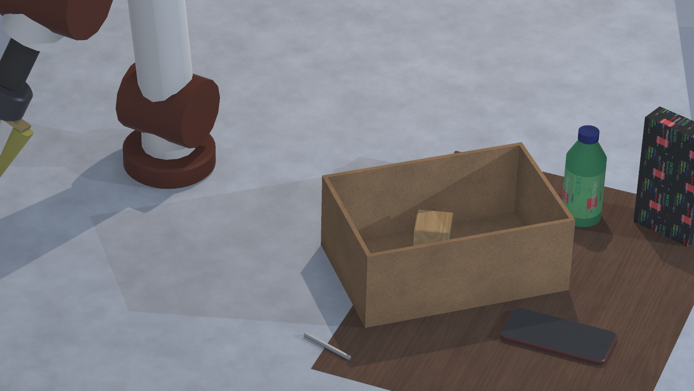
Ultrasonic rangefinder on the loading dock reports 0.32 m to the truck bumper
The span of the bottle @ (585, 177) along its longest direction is 0.15 m.
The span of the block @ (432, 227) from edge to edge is 0.05 m.
